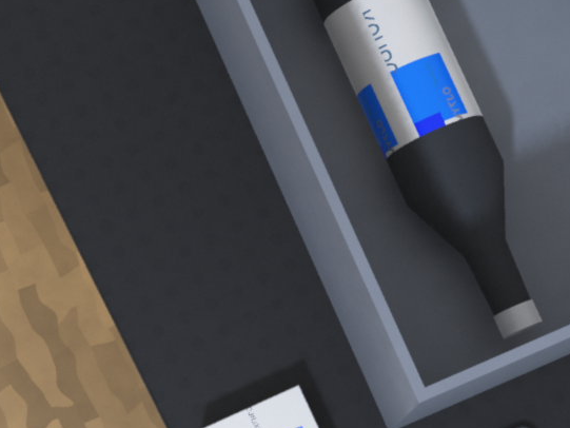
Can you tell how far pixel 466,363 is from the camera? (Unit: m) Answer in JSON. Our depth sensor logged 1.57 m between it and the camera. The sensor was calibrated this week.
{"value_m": 1.57}
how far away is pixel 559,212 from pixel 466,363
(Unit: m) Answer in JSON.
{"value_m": 0.12}
